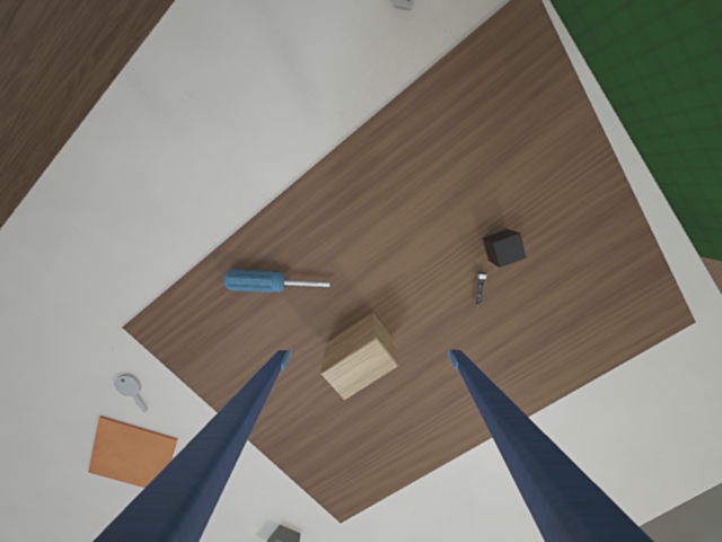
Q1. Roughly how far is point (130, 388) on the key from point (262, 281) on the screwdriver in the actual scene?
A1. about 7.7in

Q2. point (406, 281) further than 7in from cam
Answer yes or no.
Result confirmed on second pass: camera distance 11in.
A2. yes

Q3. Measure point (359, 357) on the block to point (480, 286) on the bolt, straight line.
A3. about 5.1in

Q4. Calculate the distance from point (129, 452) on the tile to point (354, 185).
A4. about 15.3in

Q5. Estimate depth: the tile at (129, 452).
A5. about 13.2in

